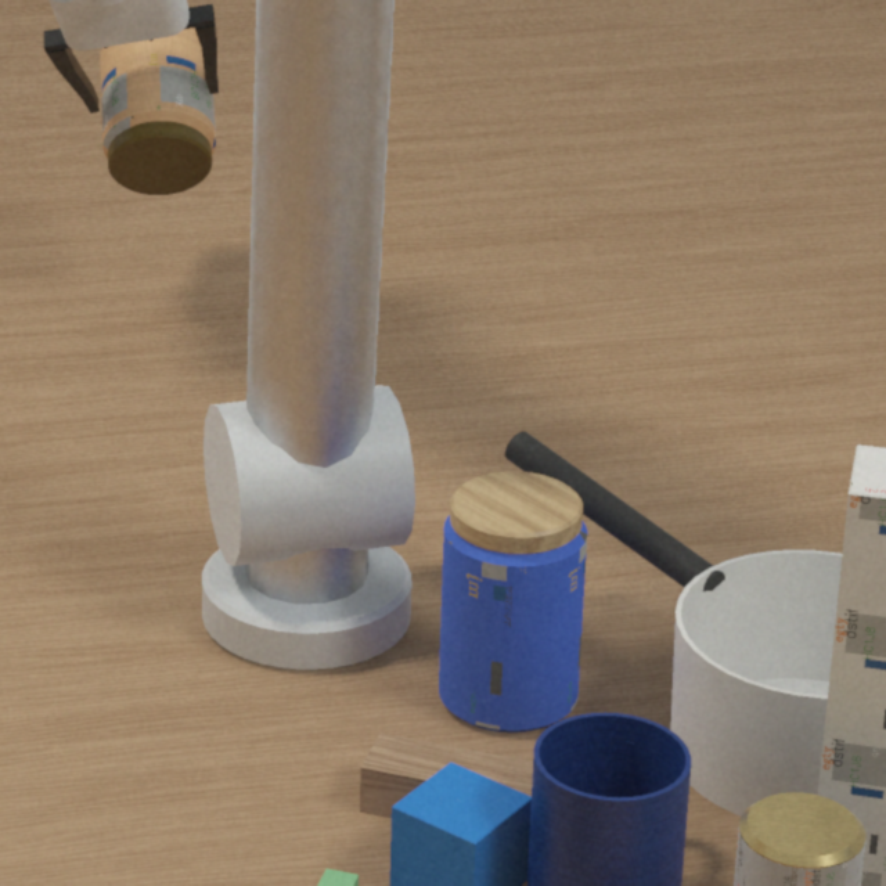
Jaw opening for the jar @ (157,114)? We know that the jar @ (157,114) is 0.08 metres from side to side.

0.08 metres

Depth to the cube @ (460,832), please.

about 1.7 metres

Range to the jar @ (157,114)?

about 2.25 metres

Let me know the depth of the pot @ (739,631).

about 1.91 metres

